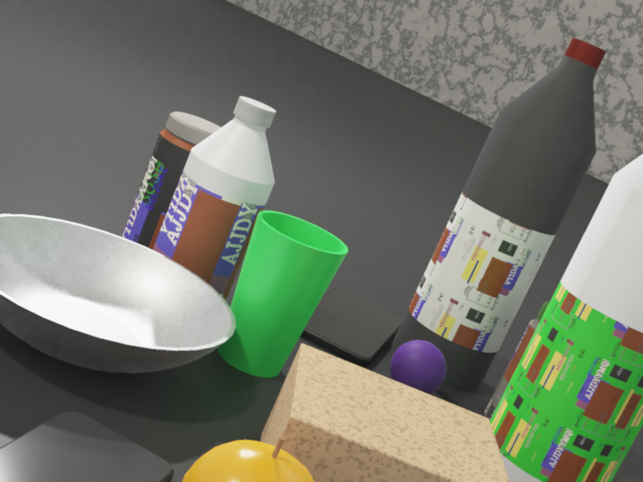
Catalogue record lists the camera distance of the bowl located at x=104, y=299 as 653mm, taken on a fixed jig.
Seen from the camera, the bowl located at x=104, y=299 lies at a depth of 653mm.
